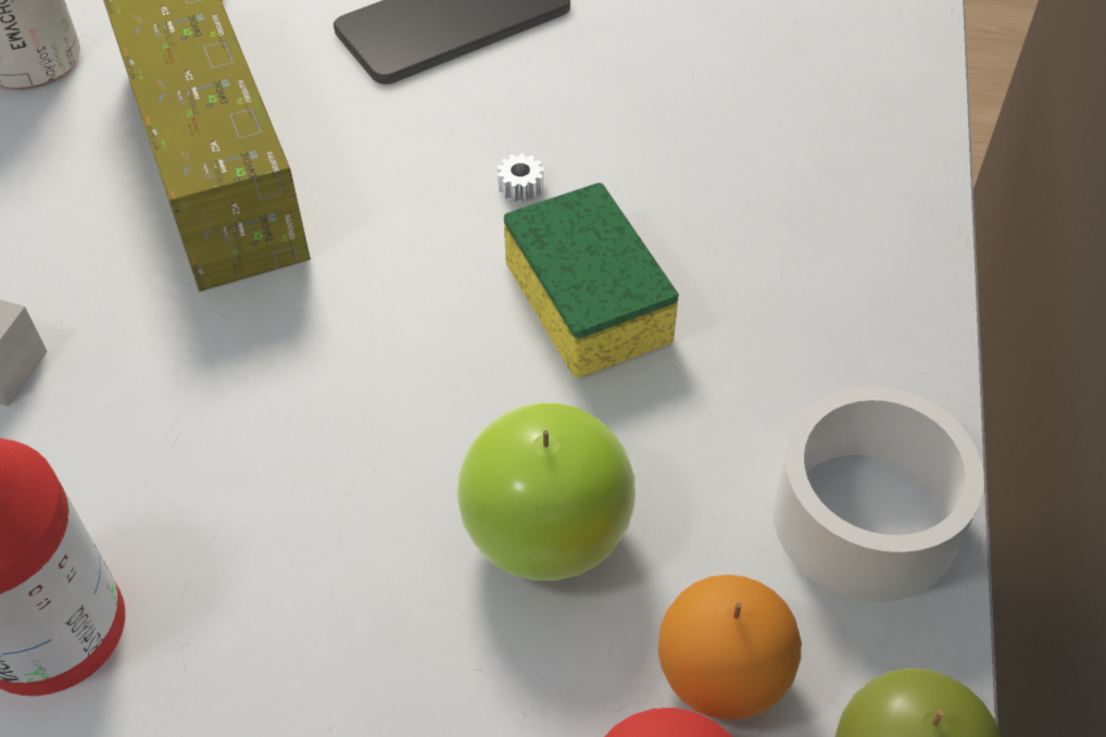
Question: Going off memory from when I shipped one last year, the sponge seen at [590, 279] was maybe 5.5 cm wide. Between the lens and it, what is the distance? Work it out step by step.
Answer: Actual size: about 6.9 cm
Edges: (533, 310), (644, 245)
Apparent size = sqrt((644 - 533)^2 + (310 - 245)^2) = 129 px
Focal length: about 1330 px
Distance = focal length * actual size / apparent size = 1330 * 6.9 / 129 = 71.1 cm
